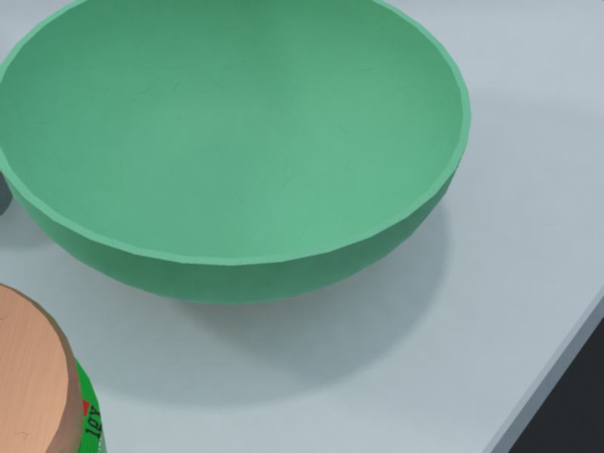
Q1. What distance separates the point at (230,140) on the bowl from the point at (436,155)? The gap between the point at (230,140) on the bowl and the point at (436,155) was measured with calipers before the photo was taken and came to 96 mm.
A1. According to the information above, 96 mm.

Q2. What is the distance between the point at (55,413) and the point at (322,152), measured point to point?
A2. I get 231 mm.

